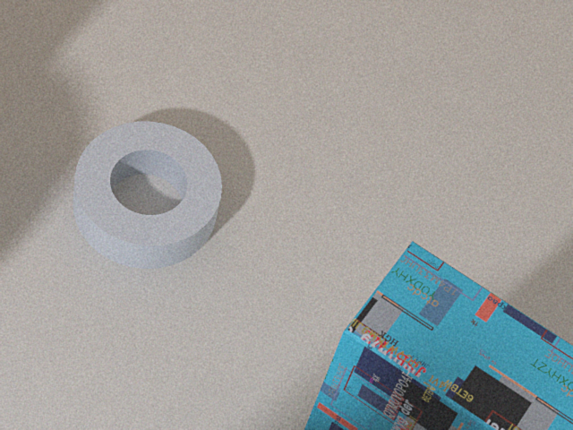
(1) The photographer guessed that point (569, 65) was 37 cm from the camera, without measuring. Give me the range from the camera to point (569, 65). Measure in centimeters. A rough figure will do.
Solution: 75 cm
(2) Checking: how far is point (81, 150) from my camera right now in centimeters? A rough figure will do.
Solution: 68 cm
